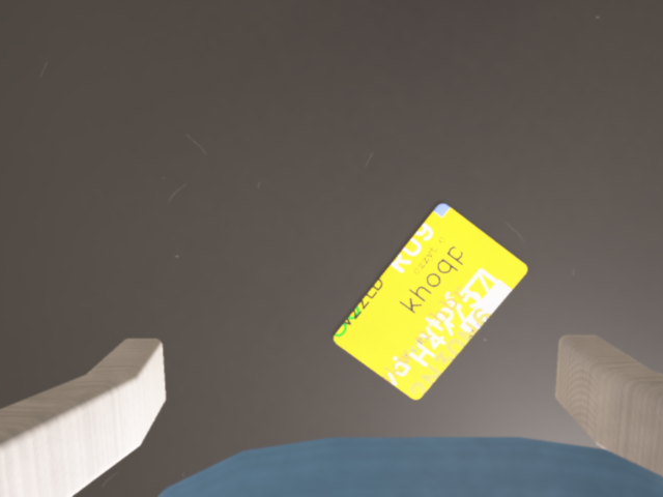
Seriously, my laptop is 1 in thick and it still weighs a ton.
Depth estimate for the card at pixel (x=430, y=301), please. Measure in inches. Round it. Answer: ~12 in
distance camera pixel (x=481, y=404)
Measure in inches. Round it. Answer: ~13 in
